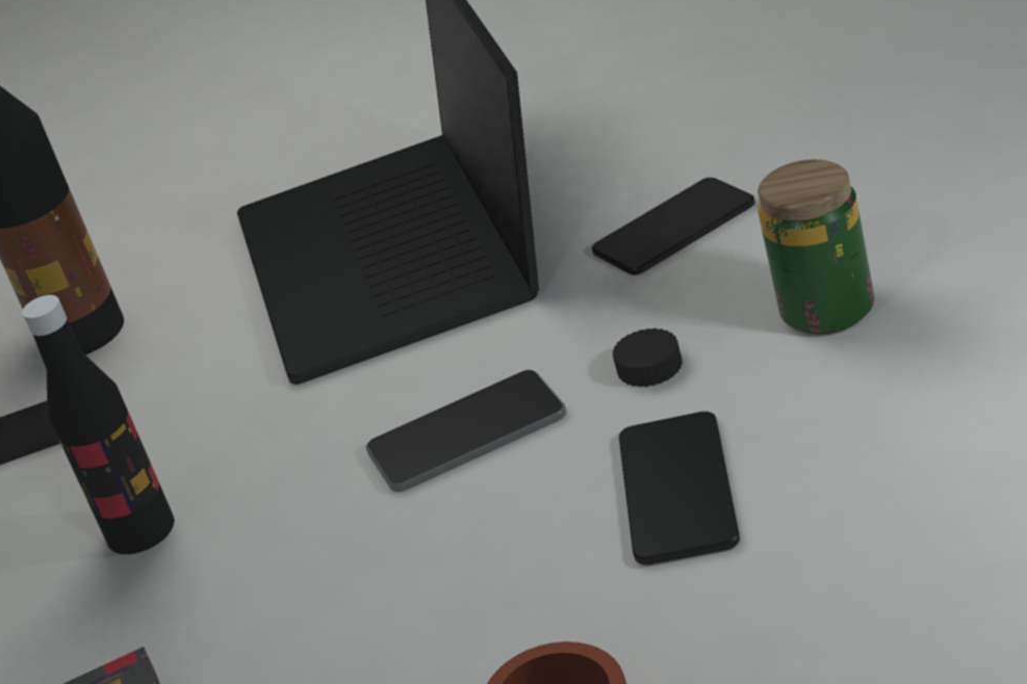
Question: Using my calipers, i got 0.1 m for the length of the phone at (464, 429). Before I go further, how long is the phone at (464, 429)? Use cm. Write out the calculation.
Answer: True span ~ 10.0 cm, as given
No estimate is needed, so the answer is 10.0 cm.
